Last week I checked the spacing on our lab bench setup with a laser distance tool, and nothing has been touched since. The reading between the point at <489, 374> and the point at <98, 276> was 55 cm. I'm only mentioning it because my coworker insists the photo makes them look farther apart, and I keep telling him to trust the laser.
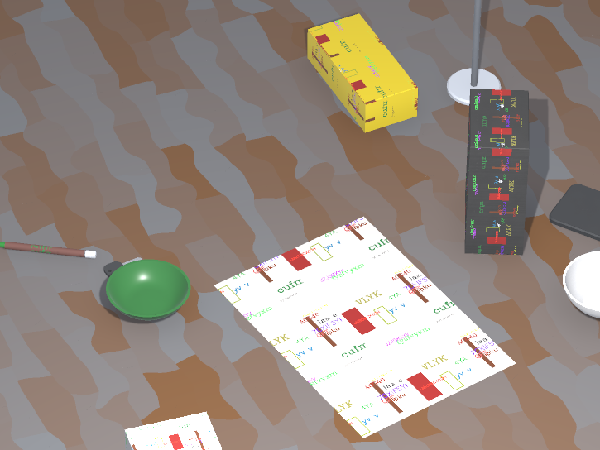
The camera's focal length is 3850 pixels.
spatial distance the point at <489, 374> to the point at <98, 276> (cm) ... 55
